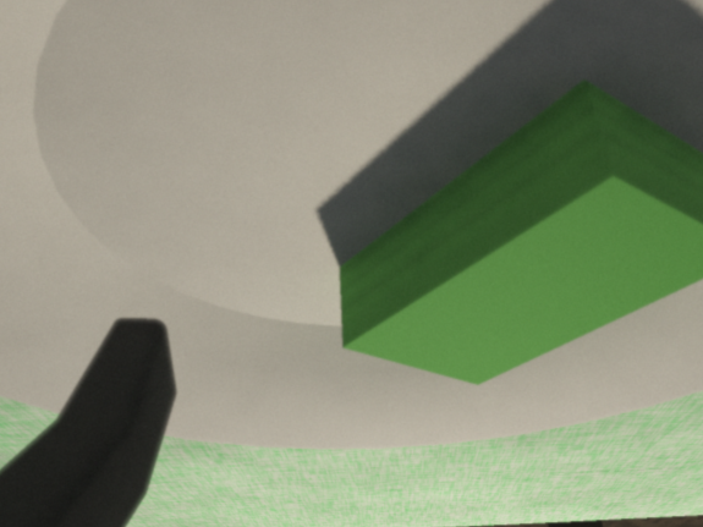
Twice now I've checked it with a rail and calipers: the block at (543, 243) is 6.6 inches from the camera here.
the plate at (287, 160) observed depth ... 7.1 inches.
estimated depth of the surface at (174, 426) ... 10.7 inches.
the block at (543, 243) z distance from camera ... 6.6 inches.
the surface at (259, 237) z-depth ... 8.2 inches.
